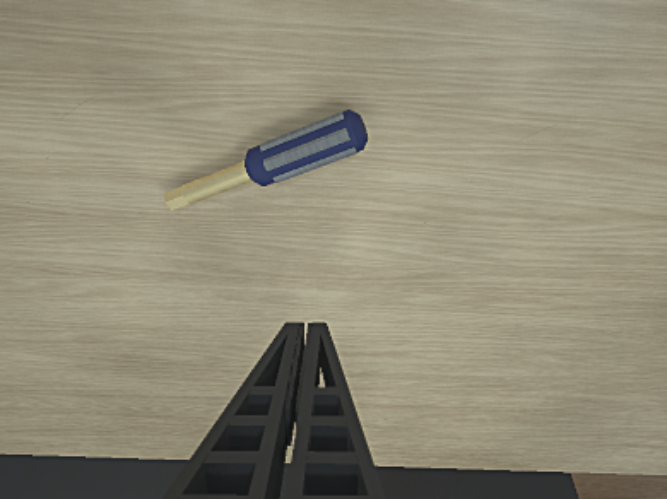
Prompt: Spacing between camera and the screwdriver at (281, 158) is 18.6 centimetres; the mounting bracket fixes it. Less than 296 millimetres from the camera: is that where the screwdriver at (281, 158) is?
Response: Yes

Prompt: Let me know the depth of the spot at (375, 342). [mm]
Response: 288 millimetres

